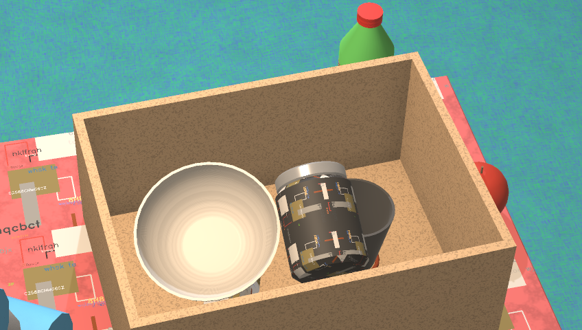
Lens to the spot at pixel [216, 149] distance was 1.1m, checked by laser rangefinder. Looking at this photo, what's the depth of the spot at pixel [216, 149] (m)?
1.1m.

